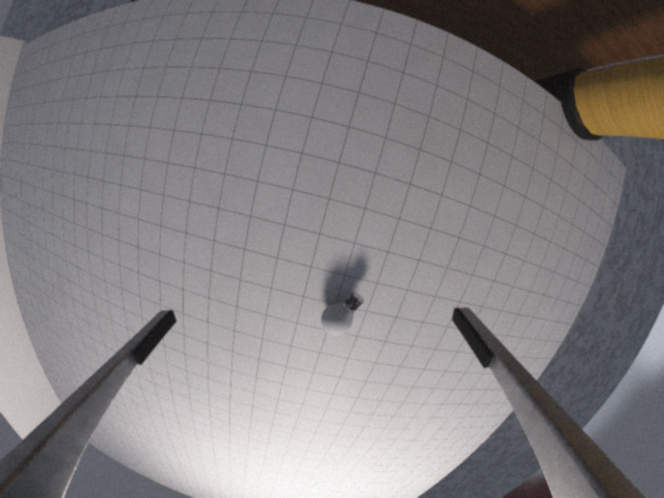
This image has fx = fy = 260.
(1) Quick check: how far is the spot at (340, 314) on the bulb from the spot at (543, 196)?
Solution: 252 millimetres
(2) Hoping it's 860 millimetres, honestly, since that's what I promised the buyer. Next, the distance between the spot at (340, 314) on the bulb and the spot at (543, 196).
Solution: approx 252 millimetres
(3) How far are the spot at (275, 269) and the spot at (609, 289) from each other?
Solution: Looks like 2473 millimetres.
